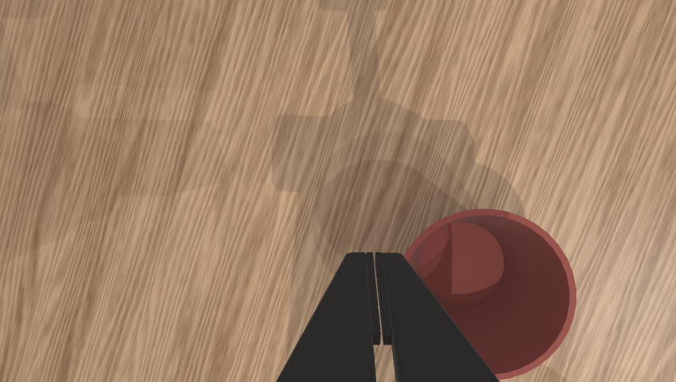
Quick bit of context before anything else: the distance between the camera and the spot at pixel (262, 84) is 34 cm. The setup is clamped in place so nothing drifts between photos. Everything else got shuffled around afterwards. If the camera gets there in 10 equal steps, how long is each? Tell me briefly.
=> That would be 3.4 cm.
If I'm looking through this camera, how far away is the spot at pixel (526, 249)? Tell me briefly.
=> Depth: 27.3 cm.
